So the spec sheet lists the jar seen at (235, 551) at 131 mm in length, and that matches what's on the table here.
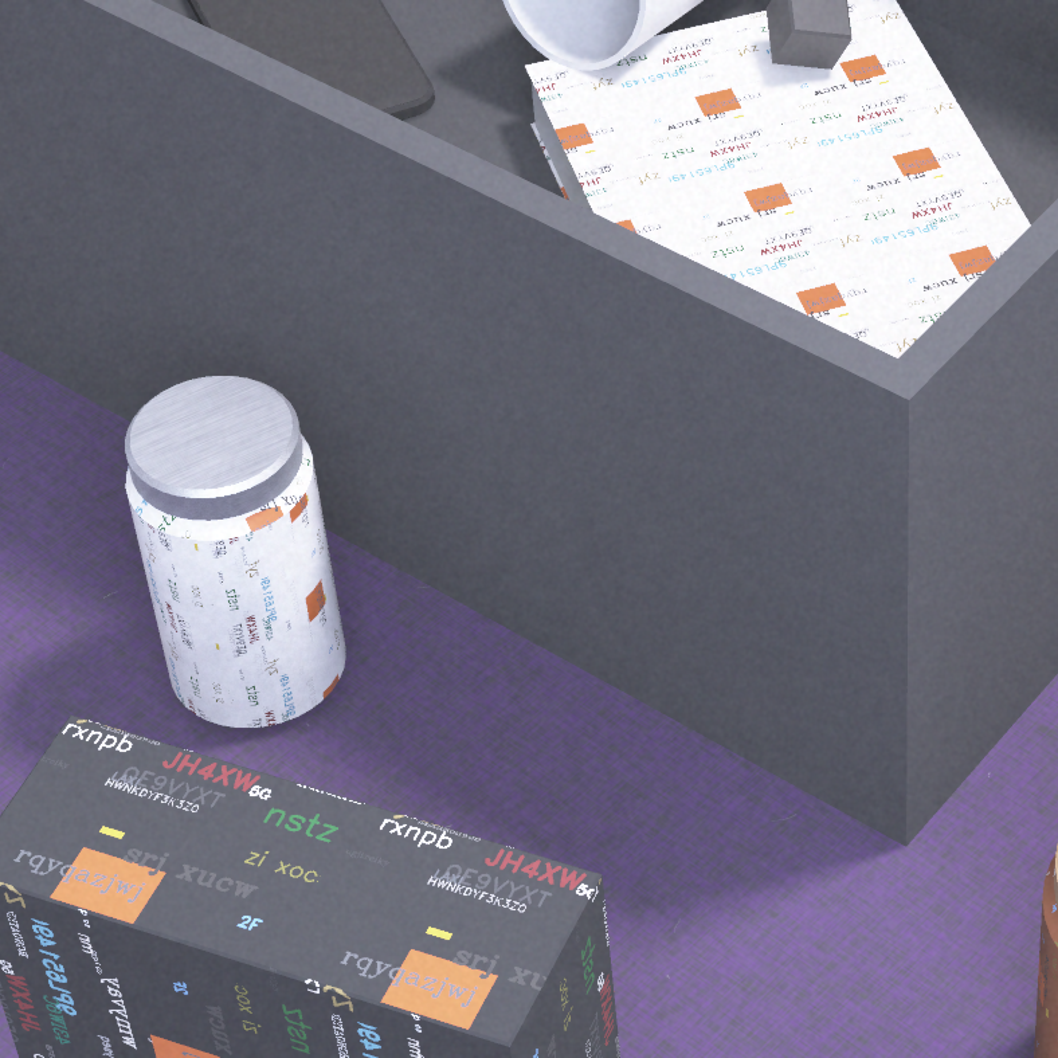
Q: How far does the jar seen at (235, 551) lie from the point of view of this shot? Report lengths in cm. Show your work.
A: True size = 13.1 cm (as stated)
Edges: (197, 379), (277, 722)
Apparent size = √((277 - 197)² + (722 - 379)²) = 352 px
Focal length ≈ 3410 px
Depth = focal length · true size / apparent size = 3410 · 13.1 / 352 = 126.9 cm
